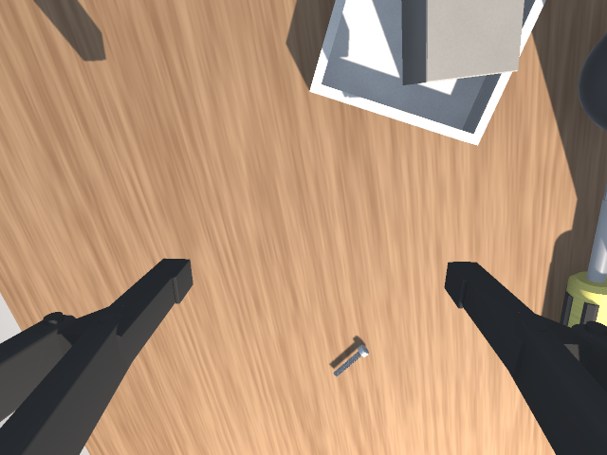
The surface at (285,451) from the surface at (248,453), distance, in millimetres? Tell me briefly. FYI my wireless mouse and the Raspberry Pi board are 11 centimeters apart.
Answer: They're about 29 mm apart.
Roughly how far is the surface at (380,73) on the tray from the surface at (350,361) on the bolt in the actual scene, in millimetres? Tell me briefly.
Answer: They're about 181 mm apart.
